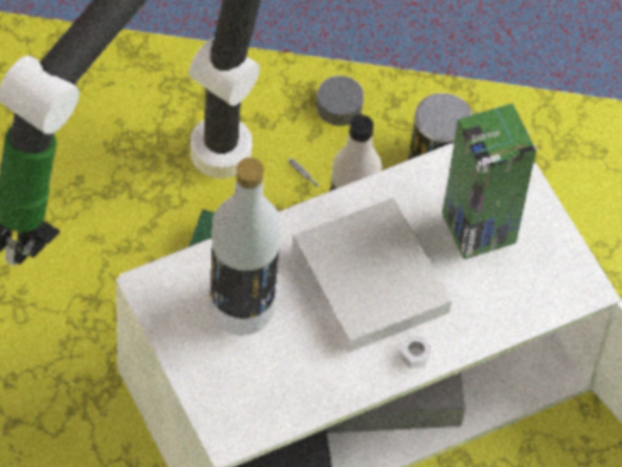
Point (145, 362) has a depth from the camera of 3.4 m.
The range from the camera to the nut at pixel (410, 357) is 3.3 m.
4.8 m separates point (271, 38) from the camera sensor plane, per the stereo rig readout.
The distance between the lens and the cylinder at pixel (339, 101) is 3.7 m.
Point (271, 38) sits 4.8 m from the camera.
